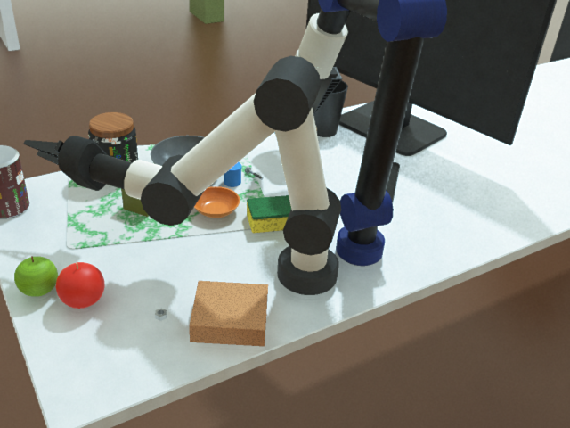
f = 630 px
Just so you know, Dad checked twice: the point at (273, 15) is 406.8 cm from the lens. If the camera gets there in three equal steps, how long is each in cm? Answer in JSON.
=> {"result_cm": 135.6}
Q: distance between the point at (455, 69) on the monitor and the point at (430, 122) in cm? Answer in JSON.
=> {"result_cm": 19.3}
